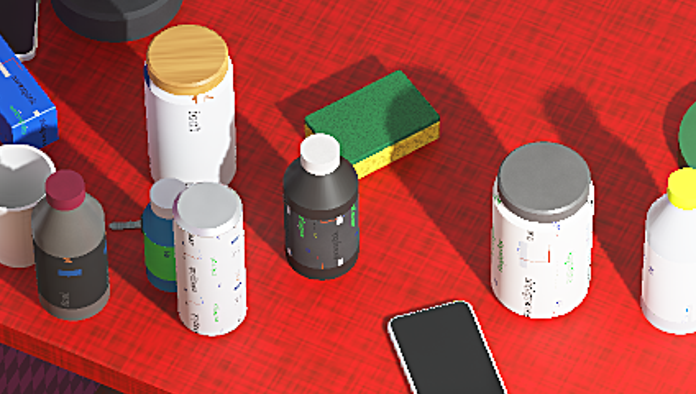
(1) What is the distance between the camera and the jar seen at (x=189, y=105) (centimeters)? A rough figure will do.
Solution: ~371 cm
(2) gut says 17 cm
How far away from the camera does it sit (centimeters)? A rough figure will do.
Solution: ~371 cm
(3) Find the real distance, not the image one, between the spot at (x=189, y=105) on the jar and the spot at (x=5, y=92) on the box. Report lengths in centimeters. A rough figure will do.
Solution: ~19 cm
